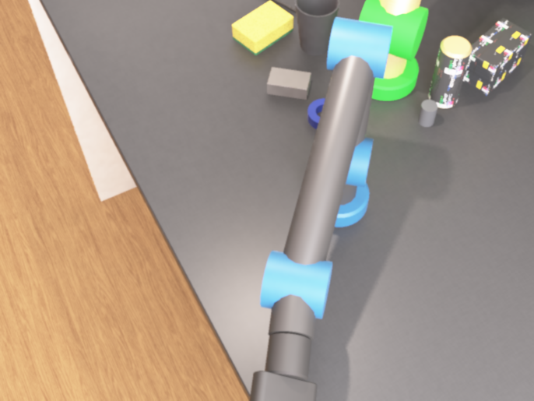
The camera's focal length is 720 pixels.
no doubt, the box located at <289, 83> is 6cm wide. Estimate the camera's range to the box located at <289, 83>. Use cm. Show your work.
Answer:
Physical span = 6.0 cm (given)
Edges: (286, 96), (290, 70)
Span in pixels = sqrt((290 - 286)^2 + (96 - 70)^2) = 26 px
Distance from the camera = focal length * physical span / span in pixels = 720 * 6.0 / 26 = 166.2 cm
